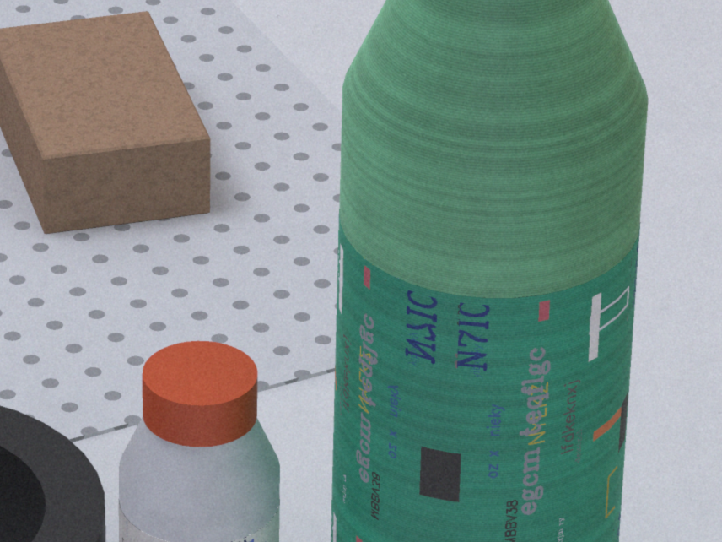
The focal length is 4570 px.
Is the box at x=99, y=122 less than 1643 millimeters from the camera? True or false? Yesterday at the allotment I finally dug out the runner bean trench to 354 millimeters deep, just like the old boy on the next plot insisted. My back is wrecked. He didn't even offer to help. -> true
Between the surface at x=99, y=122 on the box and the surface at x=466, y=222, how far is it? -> 330 millimeters
